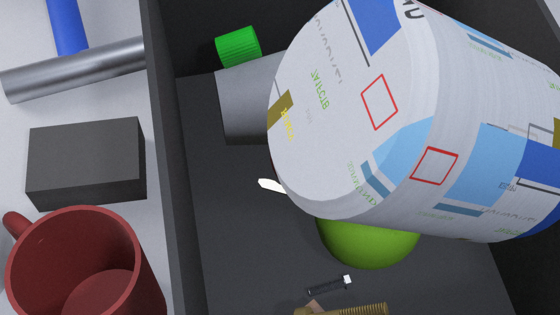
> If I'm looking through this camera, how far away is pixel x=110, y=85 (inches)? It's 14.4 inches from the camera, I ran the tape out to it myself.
14.4 inches
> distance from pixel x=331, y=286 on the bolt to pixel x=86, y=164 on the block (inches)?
5.2 inches
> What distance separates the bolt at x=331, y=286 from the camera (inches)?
11.6 inches
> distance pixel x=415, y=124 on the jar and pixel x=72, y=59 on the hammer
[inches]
10.1 inches
